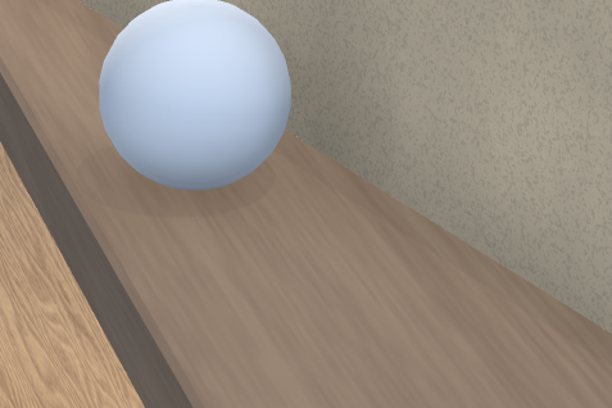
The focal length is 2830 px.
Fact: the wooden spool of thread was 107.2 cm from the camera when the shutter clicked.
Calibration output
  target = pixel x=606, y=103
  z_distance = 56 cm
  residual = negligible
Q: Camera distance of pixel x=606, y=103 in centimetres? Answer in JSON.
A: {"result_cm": 56}
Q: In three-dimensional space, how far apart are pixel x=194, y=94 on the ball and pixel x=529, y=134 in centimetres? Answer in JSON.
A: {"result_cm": 7.5}
